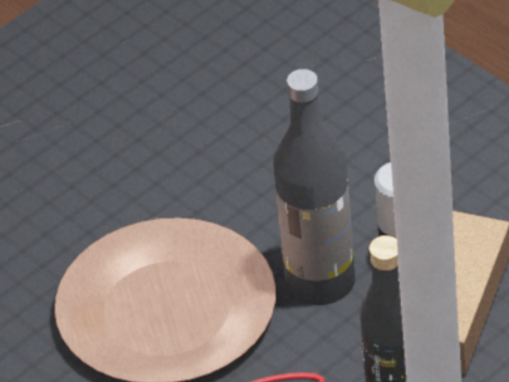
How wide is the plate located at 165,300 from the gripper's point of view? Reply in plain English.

Approximately 24cm.

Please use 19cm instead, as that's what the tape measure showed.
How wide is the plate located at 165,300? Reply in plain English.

19cm

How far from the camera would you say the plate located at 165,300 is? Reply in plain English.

The camera is 242cm from the plate located at 165,300.

